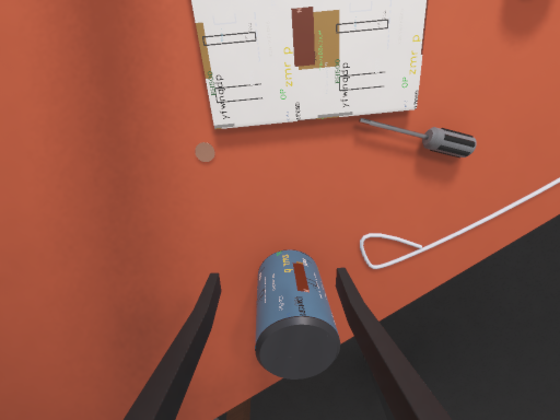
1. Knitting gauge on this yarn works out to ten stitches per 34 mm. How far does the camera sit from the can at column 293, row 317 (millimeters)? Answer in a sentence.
The camera is separated from the can at column 293, row 317 by 213 mm.
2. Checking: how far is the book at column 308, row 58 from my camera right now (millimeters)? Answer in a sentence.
Seen from the camera, the book at column 308, row 58 lies at a depth of 224 mm.
